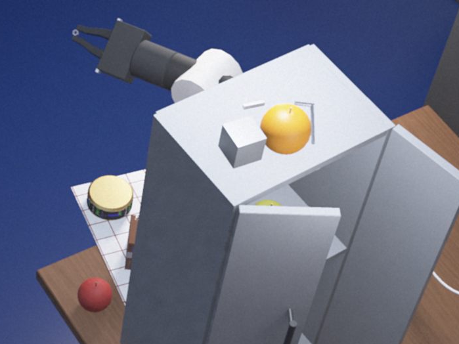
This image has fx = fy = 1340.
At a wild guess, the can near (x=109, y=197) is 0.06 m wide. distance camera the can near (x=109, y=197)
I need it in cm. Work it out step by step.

Real size ≈ 8.4 cm
Edges: (87, 198), (132, 198)
Apparent size = 132 − 87 = 45 px
Depth = focal length × real size ÷ apparent size = 1340 × 8.4 ÷ 45 = 250.1 cm
